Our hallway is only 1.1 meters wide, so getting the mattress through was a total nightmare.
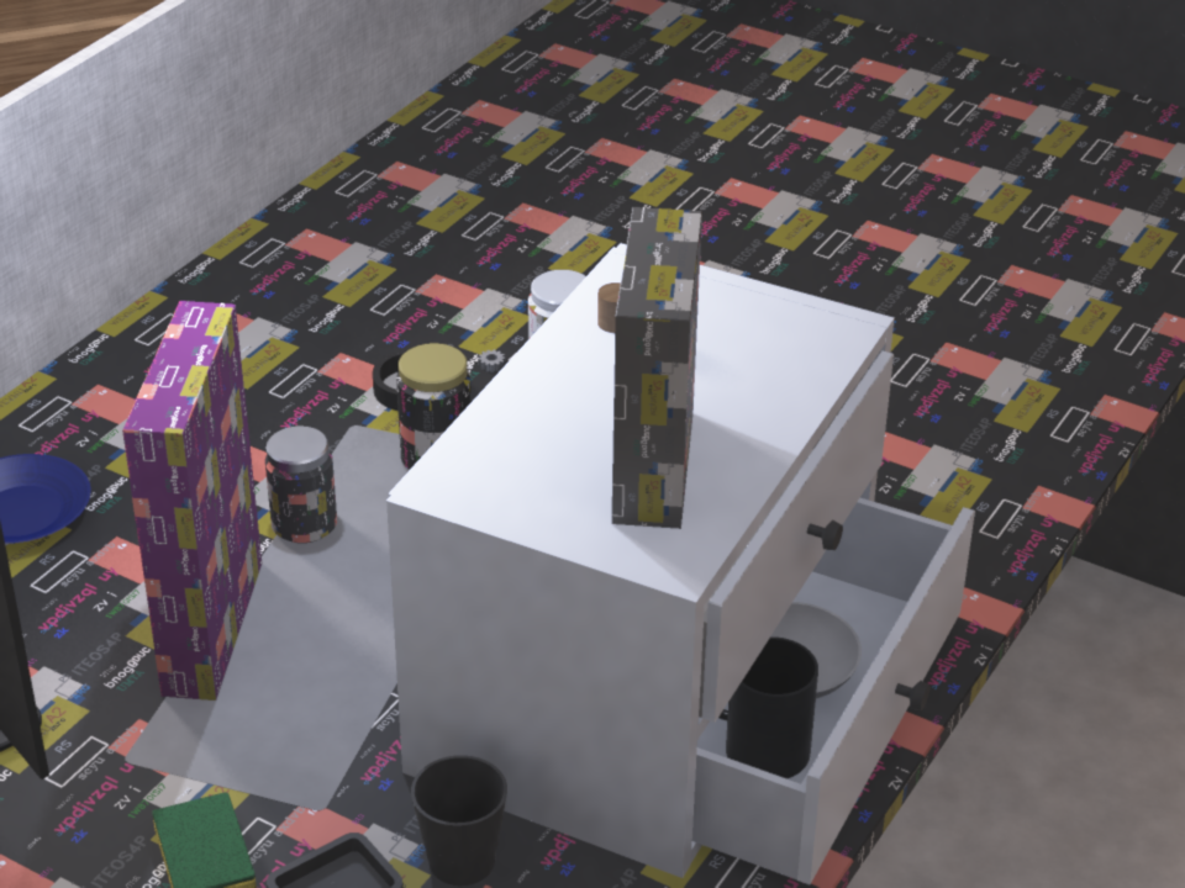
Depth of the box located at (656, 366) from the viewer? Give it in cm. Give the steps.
Physical size ≈ 26.4 cm
Endpoints: (646, 525), (661, 209)
Apparent size = √((661 - 646)² + (525 - 209)²) = 316 px
Focal length ≈ 2270 px
Depth = focal length × physical size / apparent size = 2270 × 26.4 / 316 = 189.6 cm
